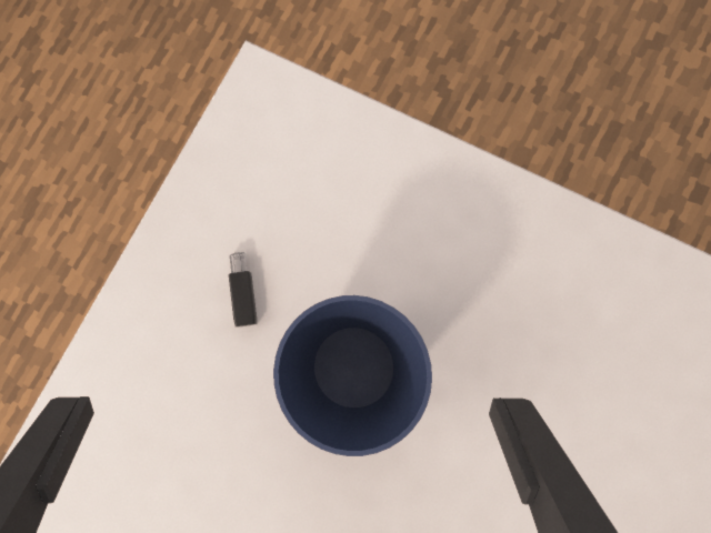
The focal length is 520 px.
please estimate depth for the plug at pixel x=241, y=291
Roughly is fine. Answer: 0.38m.
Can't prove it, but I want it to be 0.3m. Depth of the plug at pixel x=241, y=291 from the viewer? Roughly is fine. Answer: 0.38m.
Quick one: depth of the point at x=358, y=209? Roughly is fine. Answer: 0.4m.
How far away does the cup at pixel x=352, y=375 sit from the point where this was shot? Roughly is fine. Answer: 0.38m.
